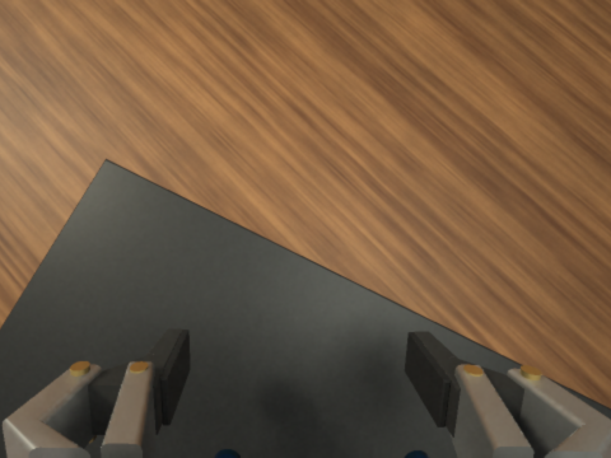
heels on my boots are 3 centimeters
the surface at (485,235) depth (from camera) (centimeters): 26
